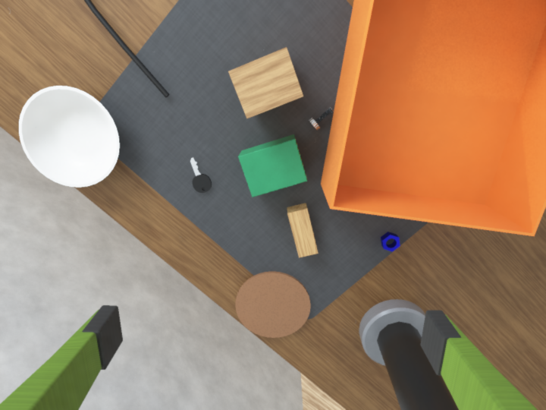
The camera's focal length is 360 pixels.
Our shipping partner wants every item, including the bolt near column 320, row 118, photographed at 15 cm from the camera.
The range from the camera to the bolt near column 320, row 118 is 38.7 cm.
